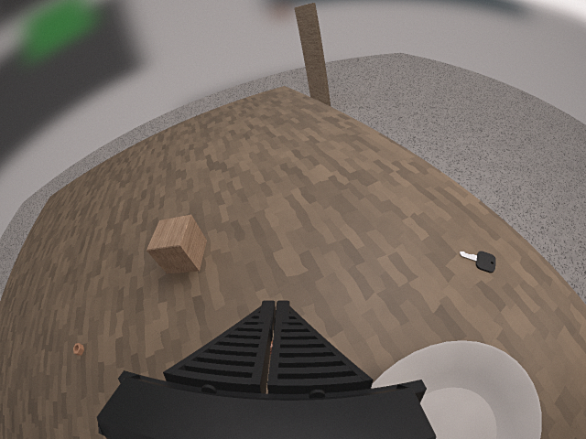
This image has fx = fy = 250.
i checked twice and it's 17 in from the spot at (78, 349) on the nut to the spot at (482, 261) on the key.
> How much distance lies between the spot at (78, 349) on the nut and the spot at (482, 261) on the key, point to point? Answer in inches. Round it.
17 in.
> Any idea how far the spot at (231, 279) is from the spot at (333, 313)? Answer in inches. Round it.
~4 in.
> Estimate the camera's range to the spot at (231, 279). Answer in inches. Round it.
~9 in.
